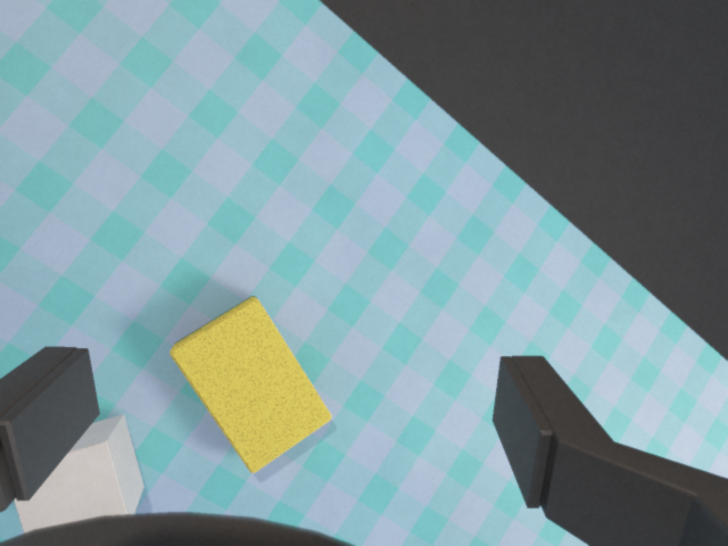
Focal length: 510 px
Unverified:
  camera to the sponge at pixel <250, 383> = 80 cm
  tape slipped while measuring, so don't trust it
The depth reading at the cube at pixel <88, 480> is 31.5 cm.
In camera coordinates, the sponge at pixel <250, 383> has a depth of 36.6 cm.
